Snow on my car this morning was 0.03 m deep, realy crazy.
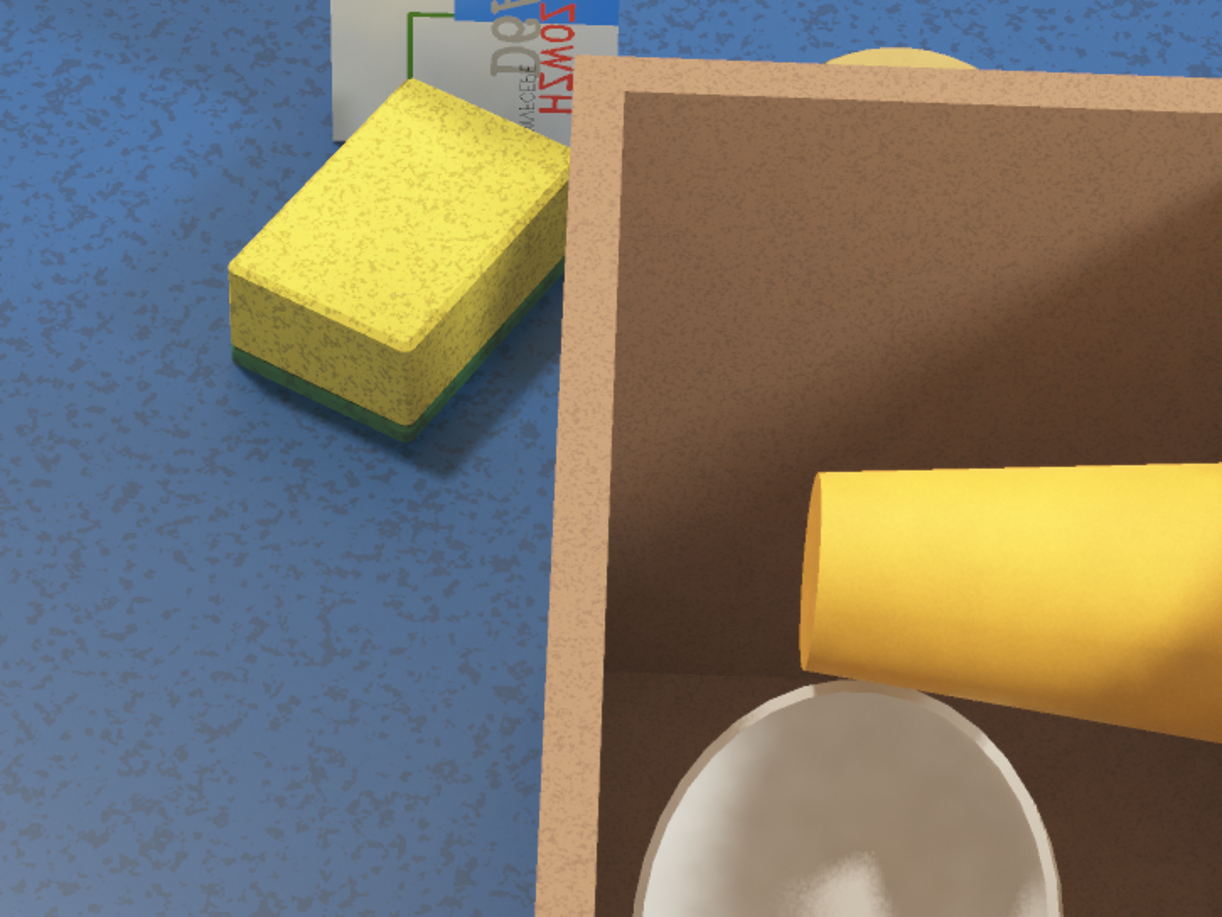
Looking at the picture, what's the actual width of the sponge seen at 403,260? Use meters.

My estimate is 0.07 m.

